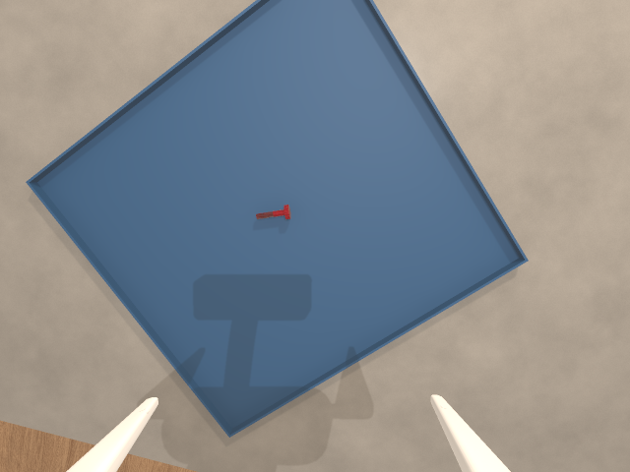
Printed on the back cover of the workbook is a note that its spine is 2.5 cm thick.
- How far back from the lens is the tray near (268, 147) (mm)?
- roughly 284 mm
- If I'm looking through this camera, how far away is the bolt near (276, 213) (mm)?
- roughly 285 mm
